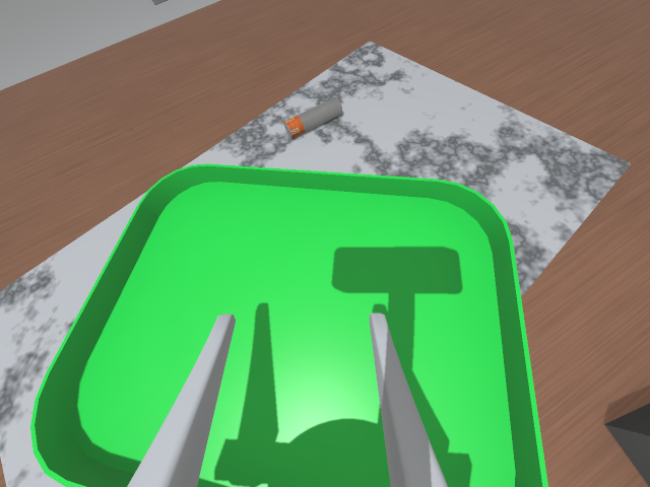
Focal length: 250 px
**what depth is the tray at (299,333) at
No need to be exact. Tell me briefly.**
Around 15 cm.

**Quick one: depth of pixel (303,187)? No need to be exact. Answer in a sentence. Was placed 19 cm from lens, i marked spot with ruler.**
It's 19 cm away.

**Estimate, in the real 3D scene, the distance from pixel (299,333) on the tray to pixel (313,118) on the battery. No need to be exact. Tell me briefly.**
Straight line: 17 cm.

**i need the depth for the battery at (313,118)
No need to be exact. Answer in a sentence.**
That's 21 cm.

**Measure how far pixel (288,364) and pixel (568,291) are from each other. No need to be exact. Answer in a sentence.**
I get 17 cm.

